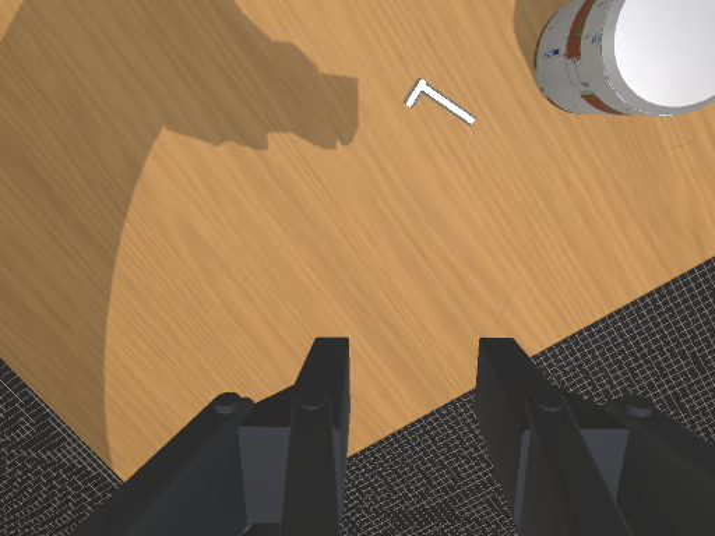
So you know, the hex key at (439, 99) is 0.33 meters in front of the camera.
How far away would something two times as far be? Going by the figure you gave, it's 0.66 meters.
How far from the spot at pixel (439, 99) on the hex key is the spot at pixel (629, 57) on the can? I get 0.128 meters.
